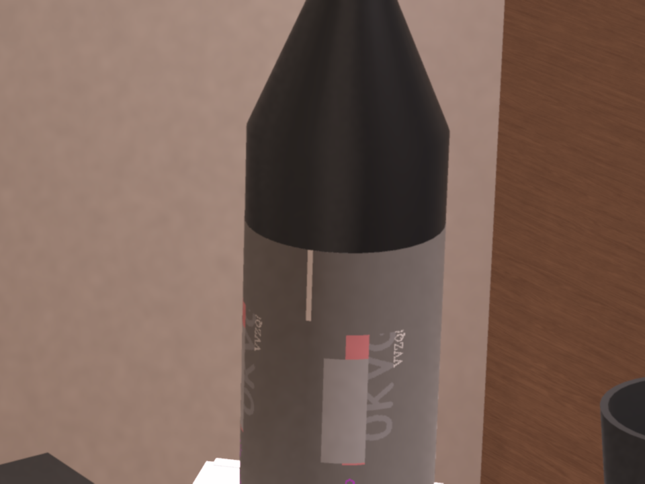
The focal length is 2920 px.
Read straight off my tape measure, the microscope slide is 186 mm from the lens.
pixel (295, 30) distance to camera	1070 mm
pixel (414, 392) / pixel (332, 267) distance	64 mm
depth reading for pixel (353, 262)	1067 mm
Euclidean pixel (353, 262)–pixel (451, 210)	2326 mm
